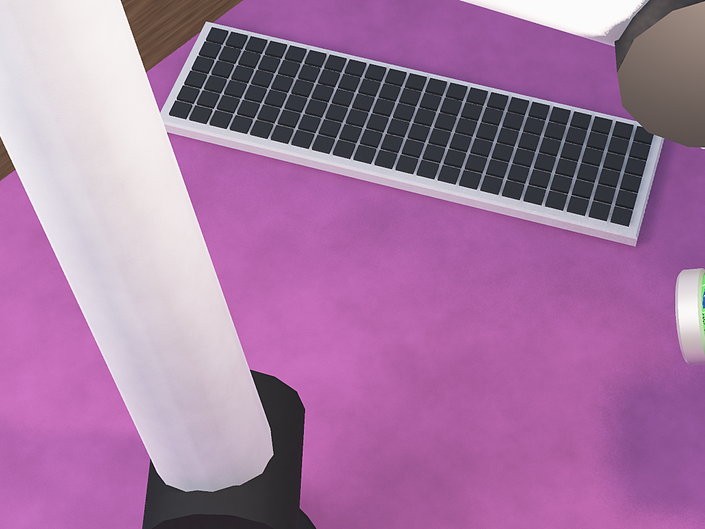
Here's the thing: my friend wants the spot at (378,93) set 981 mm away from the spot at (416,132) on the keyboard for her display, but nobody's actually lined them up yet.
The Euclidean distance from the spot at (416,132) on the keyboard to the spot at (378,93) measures 58 mm.
